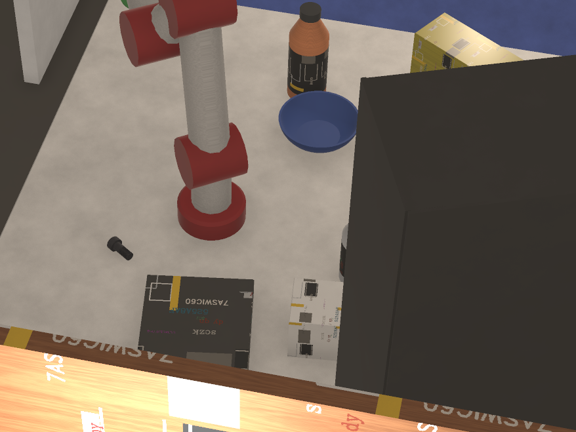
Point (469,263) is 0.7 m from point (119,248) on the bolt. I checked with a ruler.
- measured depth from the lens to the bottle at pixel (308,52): 2.1 m
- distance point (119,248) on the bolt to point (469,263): 0.7 m
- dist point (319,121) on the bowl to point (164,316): 0.4 m
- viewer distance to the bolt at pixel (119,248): 2 m
